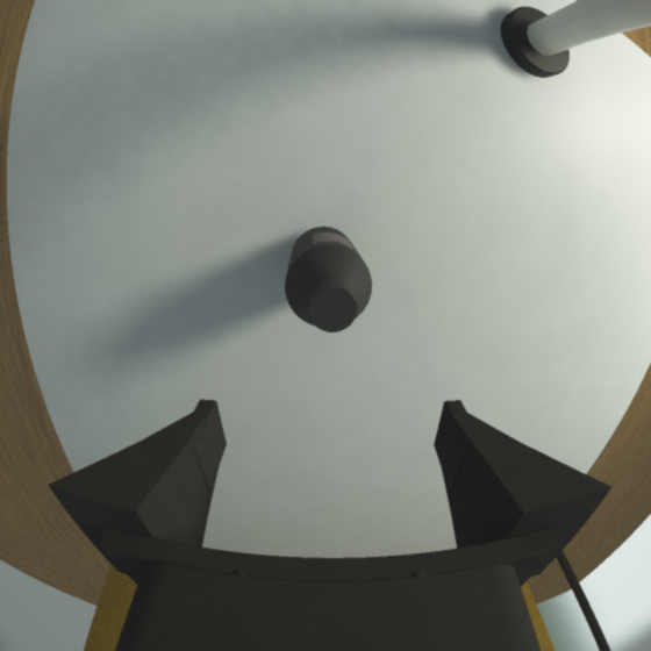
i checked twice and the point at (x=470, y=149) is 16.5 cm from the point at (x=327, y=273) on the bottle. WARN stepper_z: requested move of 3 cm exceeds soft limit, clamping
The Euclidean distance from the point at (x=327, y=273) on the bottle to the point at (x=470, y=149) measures 16.5 cm.
